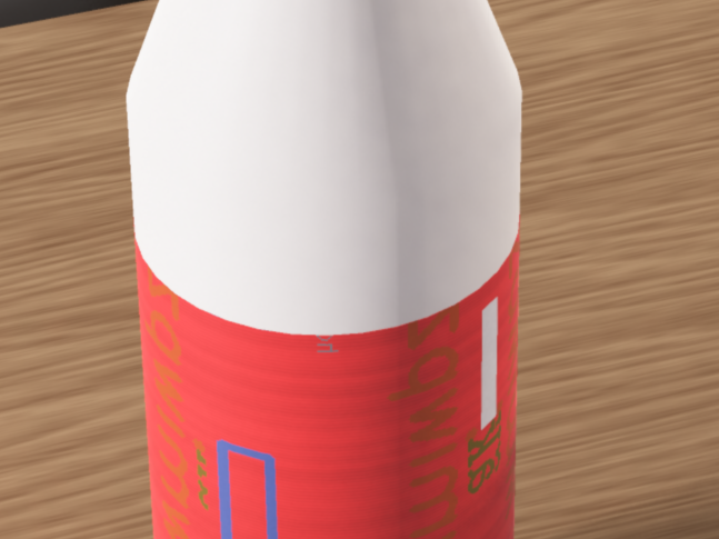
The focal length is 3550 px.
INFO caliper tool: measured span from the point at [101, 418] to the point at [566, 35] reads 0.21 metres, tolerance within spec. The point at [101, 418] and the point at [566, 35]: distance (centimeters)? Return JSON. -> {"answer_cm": 21}
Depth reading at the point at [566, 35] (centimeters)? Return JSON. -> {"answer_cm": 102.1}
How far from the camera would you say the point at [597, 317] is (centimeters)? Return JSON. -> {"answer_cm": 91.7}
